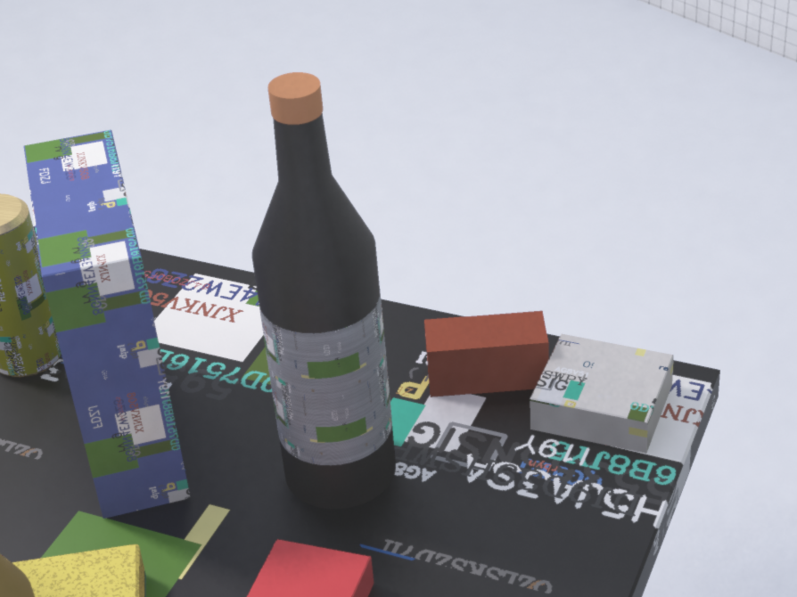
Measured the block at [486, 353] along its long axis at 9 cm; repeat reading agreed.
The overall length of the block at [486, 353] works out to 9 cm.
